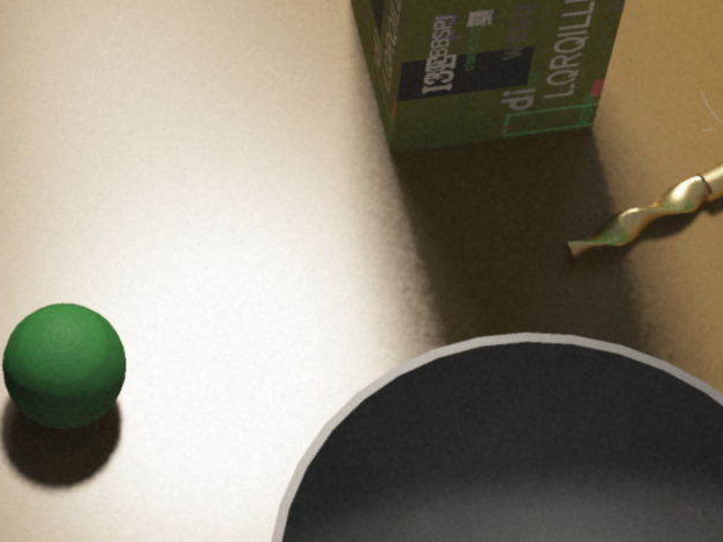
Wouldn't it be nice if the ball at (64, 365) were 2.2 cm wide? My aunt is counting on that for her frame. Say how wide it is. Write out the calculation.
Distance from the camera ≈ 73.2 cm
Opposite edges: (2, 365), (126, 365)
Size in the image = 126 - 2 = 124 px
Focal length ≈ 2330 px
Physical size = distance from the camera · size in the image / focal length = 73.2 · 124 / 2330 = 3.9 cm
